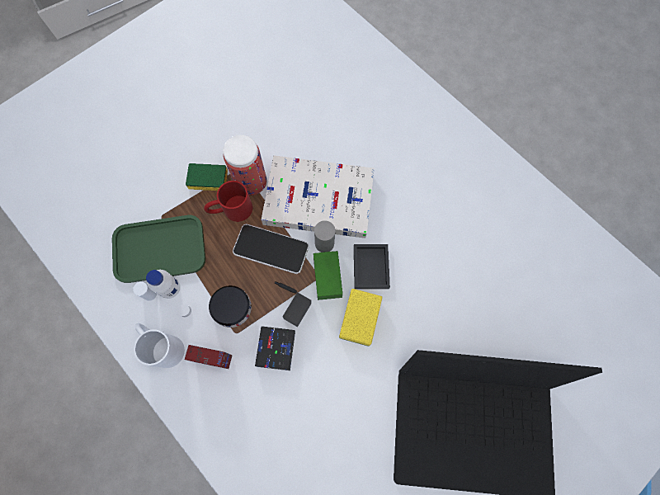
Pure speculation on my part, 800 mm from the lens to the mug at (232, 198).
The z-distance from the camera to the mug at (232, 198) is 1059 mm.
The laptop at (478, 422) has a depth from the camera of 914 mm.
